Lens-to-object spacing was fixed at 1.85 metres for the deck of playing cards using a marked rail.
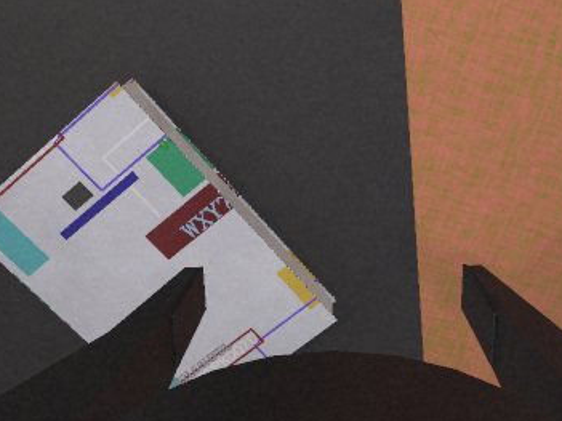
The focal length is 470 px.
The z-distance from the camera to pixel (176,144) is 0.25 metres.
